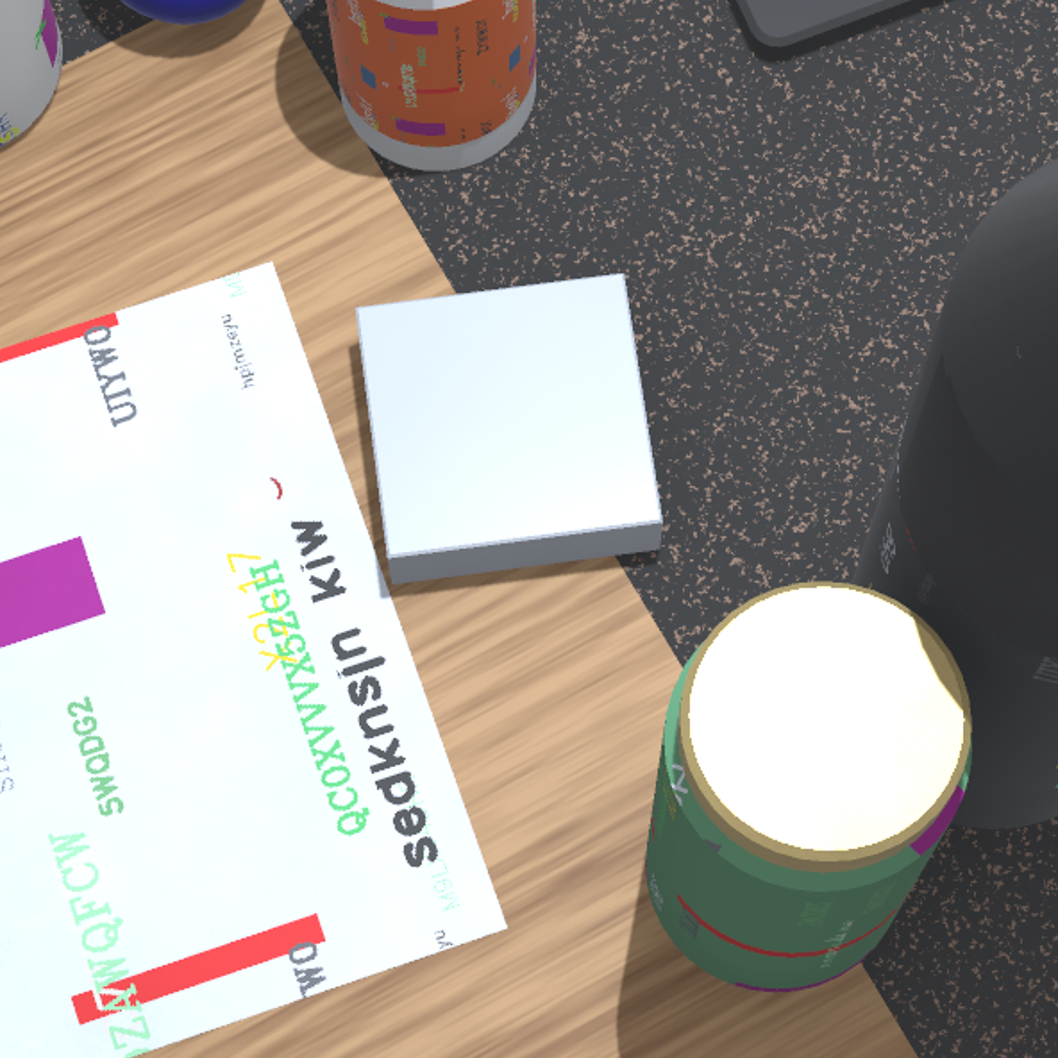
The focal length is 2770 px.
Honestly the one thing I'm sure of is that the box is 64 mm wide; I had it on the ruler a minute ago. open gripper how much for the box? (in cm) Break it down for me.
Actual span = 6.4 cm (from the question)
Answer: 6.4 cm
